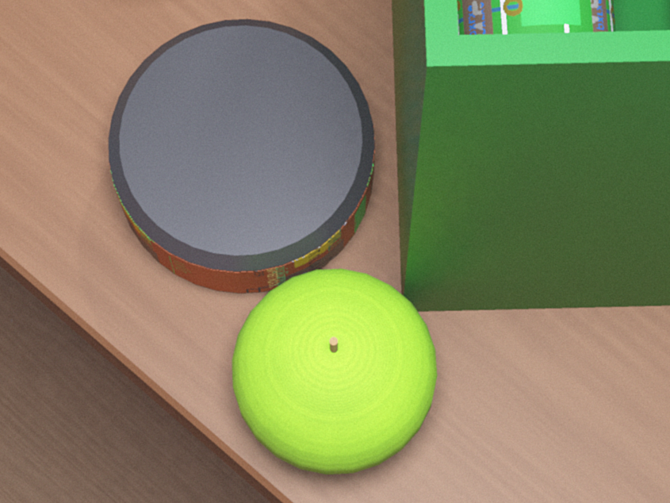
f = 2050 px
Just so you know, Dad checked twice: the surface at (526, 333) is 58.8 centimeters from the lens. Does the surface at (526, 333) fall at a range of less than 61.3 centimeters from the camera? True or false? true
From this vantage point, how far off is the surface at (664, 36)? 40.5 centimeters
